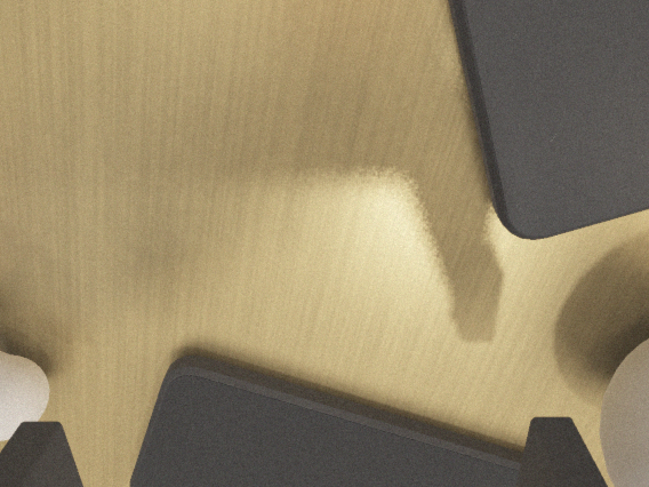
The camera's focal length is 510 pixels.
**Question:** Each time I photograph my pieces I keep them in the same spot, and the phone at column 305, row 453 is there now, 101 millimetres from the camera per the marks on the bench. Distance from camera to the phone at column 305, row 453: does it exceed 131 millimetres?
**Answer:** Nope.

